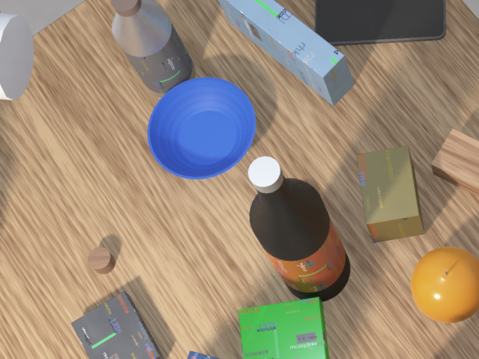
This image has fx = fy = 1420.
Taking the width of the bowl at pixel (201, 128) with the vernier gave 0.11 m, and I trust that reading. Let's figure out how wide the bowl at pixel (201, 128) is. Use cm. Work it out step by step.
Real size ≈ 11.0 cm (your figure)
Answer: 11.0 cm
